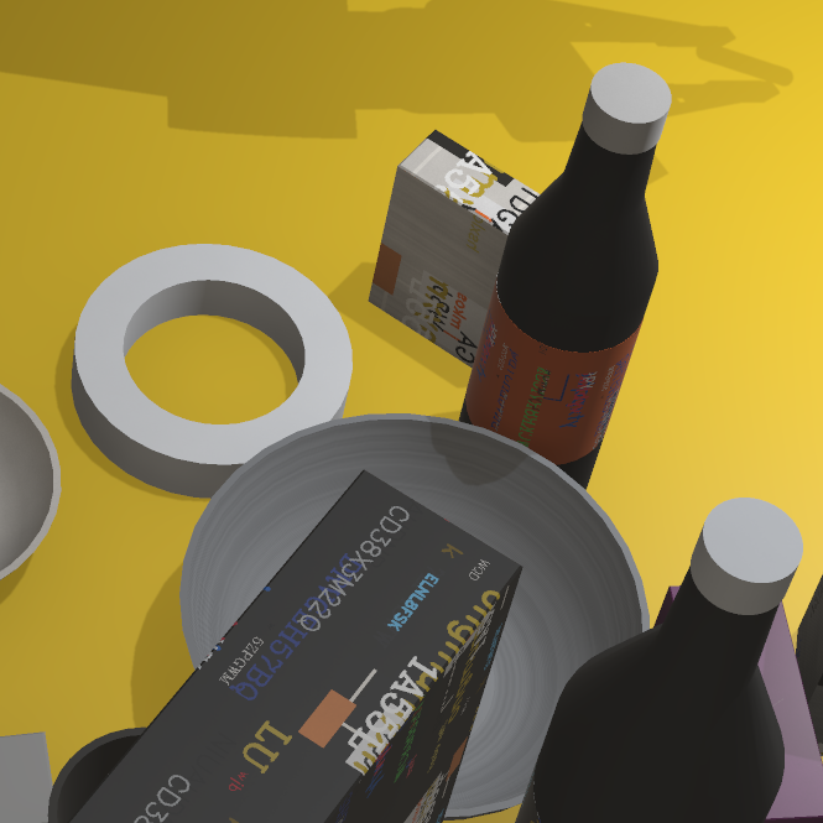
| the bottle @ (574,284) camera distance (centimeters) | 110.6 |
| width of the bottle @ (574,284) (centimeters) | 5.8 |
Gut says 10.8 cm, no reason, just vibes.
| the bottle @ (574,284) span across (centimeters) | 5.8 |
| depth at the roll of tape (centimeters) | 124.6 |
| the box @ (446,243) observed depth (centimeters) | 122.2 |
